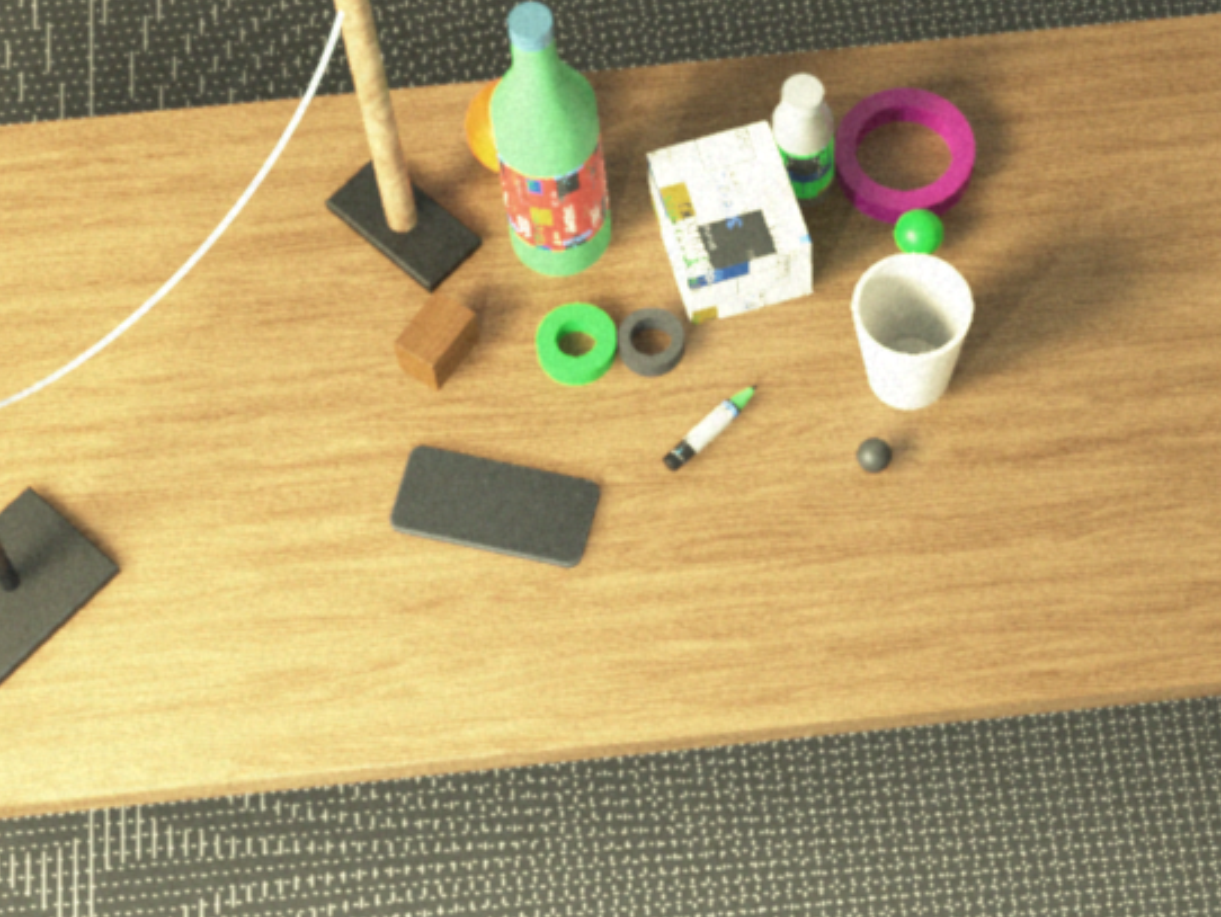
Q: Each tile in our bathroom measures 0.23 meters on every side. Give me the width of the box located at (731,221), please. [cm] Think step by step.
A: Distance ~ 247.5 cm
Opposite edges: (666, 240), (796, 203)
Apparent span = sqrt((796 - 666)**2 + (240 - 203)**2) = 135 px
Focal length ~ 3360 px
True span = distance * apparent span / focal length = 247.5 * 135 / 3360 = 9.9 cm
